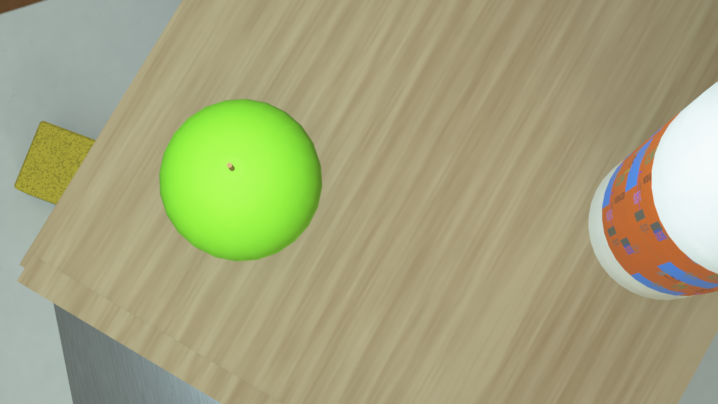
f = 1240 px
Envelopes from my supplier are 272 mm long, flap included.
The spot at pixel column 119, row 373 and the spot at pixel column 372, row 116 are 533 mm apart.
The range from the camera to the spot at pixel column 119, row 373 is 1086 mm.
